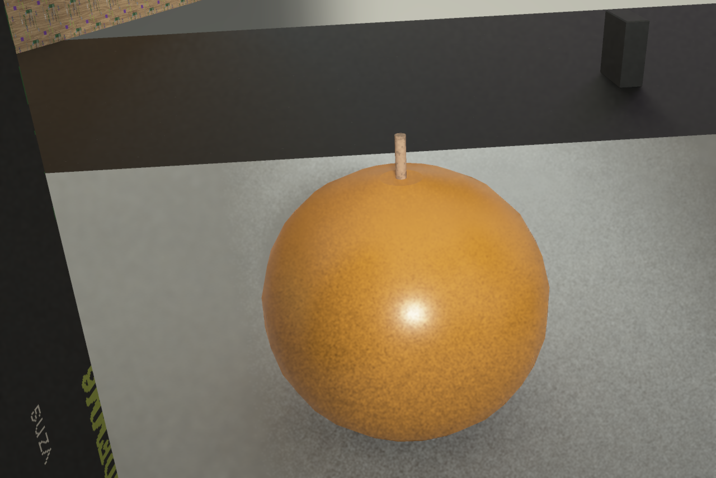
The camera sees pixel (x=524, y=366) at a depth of 17.4 cm.
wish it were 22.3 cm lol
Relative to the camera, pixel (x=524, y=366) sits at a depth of 17.4 cm.
